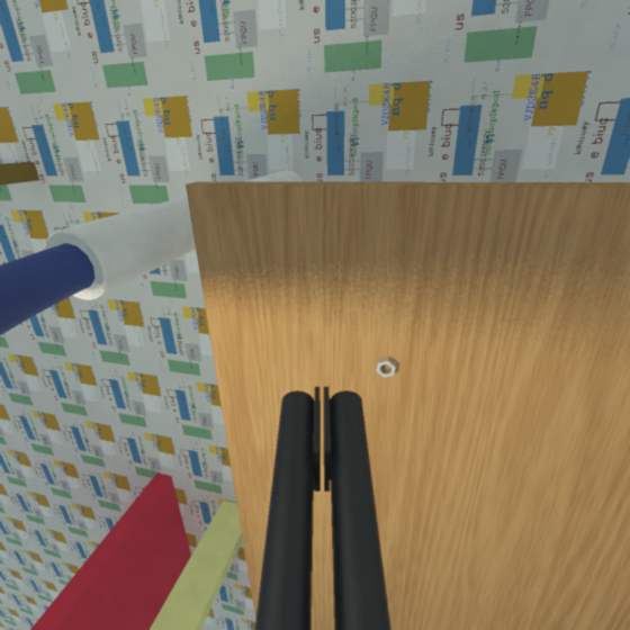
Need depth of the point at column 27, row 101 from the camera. 129cm
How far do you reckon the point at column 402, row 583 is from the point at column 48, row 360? 188cm
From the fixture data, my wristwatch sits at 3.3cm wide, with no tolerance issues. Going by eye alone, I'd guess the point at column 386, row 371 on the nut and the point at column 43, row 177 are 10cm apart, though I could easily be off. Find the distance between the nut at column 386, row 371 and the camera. 43cm
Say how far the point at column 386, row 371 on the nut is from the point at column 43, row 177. 155cm
